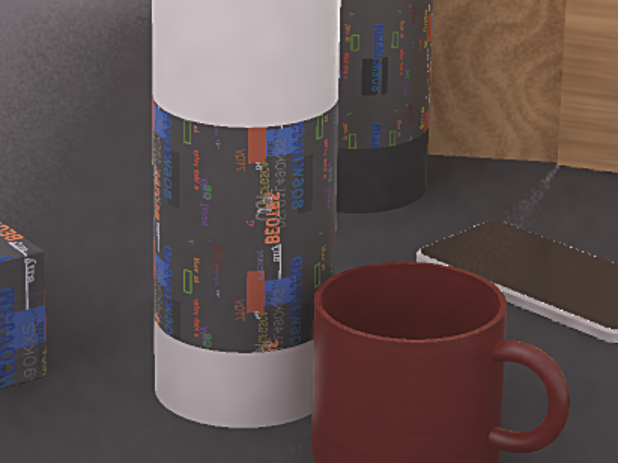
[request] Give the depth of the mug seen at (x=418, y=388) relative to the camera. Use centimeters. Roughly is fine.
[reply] Roughly 120 cm.
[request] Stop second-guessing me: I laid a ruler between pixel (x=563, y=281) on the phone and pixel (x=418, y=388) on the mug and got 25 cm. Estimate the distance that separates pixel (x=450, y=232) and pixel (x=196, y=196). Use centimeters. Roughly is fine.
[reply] 30 cm
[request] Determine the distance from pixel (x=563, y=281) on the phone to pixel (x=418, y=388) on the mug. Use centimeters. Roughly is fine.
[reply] It comes to 25 cm.
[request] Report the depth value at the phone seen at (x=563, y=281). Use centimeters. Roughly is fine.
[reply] That's 146 cm.
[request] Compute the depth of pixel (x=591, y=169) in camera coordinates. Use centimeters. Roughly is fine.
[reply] It's 162 cm away.
